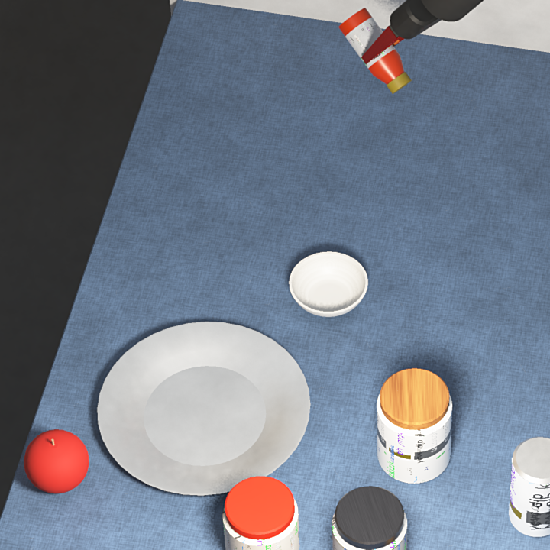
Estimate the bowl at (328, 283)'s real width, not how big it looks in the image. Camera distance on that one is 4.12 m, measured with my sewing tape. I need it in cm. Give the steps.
Depth = 412.0 cm, as given
Edge pixels: (289, 284), (367, 284)
Span in the image = 367 - 289 = 78 px
Focal length: about 2590 px
Actual span = depth * span in the image / focal length = 412.0 * 78 / 2590 = 12.4 cm
